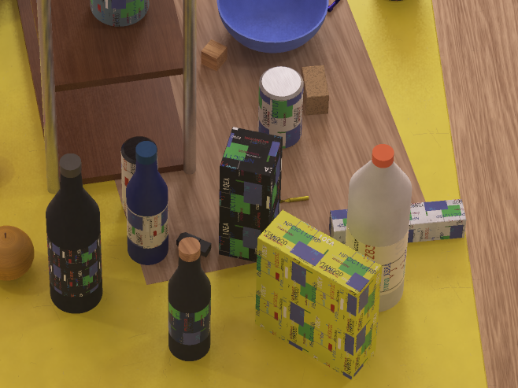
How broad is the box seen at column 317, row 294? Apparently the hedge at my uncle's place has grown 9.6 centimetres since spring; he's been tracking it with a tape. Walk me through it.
Depth: about 429.1 cm
Edges: (256, 260), (376, 328)
Size in pixels = sqrt((376 - 256)^2 + (328 - 260)^2) = 138 px
Focal length: about 3070 px
True size = depth * size in pixels / focal length = 429.1 * 138 / 3070 = 19.3 cm
